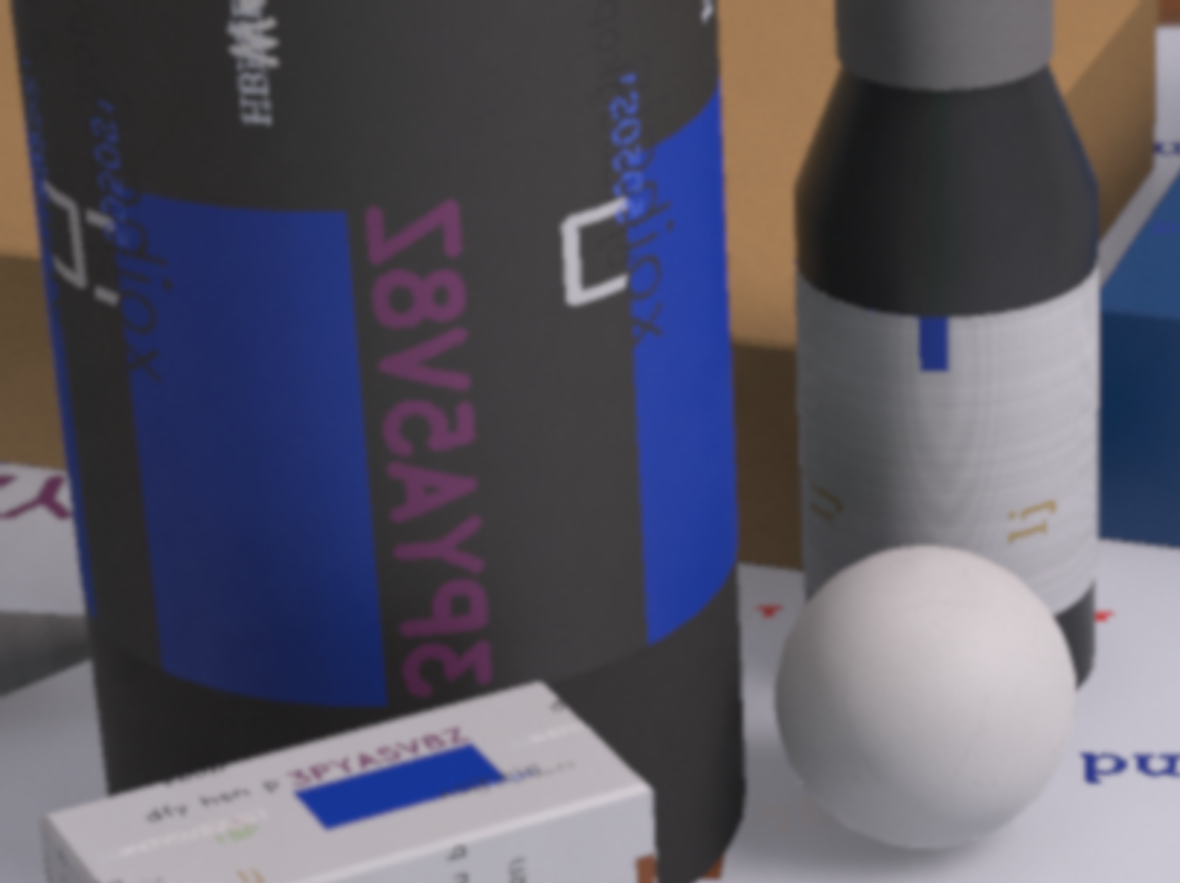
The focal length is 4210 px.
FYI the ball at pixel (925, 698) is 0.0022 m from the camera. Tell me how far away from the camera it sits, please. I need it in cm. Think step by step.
0.0022 m can't be right, so I'll go by the picture.
Real size: about 4.0 cm
Edge pixels: (818, 803), (1030, 592)
Apparent size = sqrt((1030 - 818)^2 + (803 - 592)^2) = 299 px
Distance from the camera = focal length * real size / apparent size = 4210 * 4.0 / 299 = 56.3 cm
